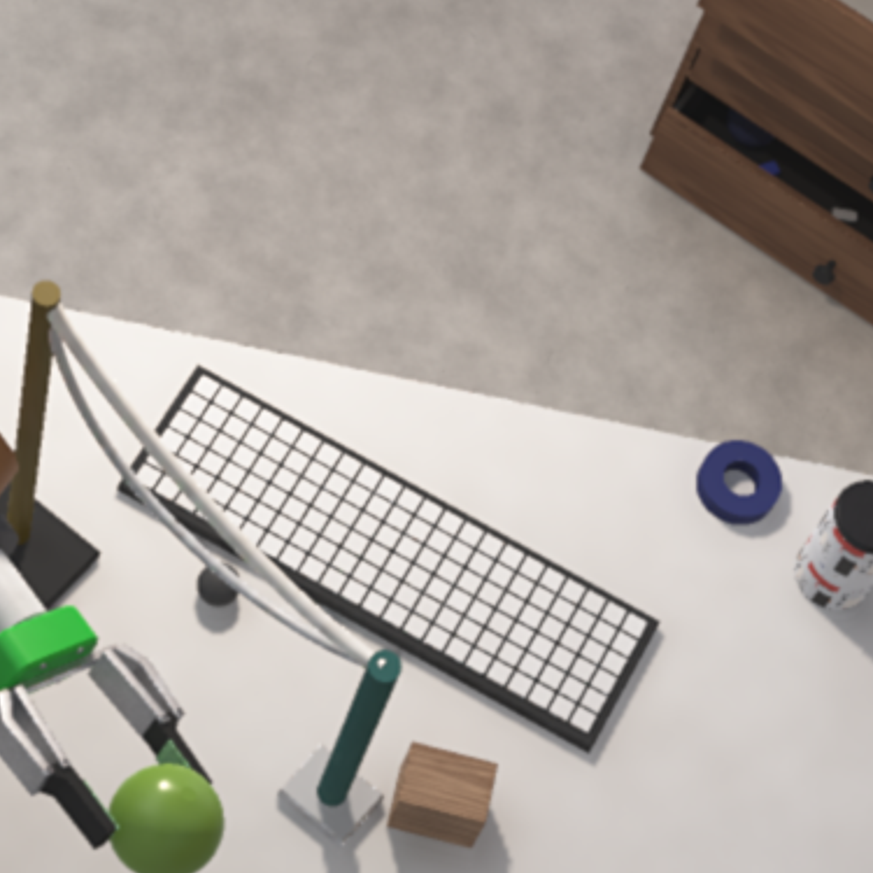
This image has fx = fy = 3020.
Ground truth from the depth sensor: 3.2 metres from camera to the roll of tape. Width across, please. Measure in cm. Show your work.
Depth: about 320.0 cm (from the question)
Edges: (708, 452), (768, 512)
Size in pixels = sqrt((768 - 708)^2 + (512 - 452)^2) = 85 px
Actual size = depth * size in pixels / focal length = 320.0 * 85 / 3020 = 9.0 cm
